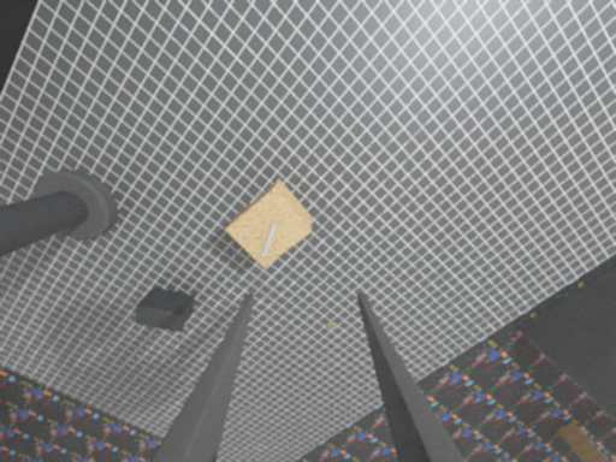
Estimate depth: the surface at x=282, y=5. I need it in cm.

24.7

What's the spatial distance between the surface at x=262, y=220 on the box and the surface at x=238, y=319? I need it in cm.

15.1

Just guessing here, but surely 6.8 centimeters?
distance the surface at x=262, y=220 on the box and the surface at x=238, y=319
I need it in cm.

15.1

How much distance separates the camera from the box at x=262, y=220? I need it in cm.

26.9

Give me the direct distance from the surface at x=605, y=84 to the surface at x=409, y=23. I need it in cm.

24

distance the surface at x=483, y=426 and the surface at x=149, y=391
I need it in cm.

199.7

